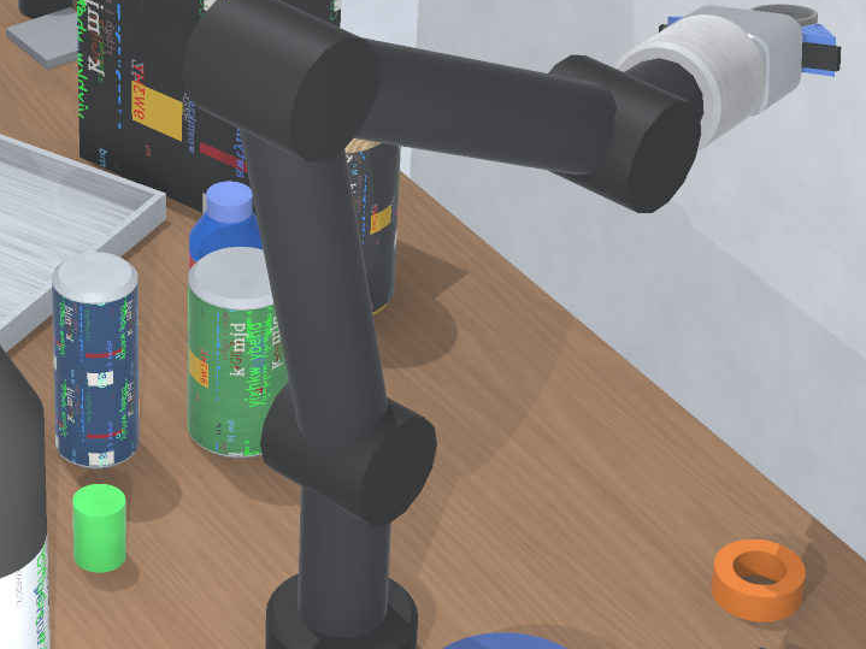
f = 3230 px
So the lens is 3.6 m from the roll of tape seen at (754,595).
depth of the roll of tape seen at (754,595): 3.6 m
